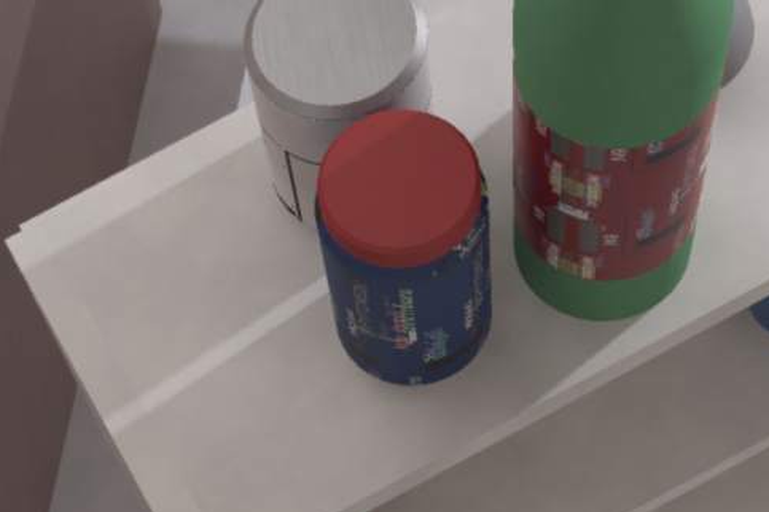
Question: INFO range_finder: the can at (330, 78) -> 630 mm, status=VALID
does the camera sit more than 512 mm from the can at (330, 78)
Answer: yep

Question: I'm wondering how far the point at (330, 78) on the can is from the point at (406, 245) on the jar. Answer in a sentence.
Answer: A string stretched from the point at (406, 245) on the jar to the point at (330, 78) on the can would measure 70 mm.

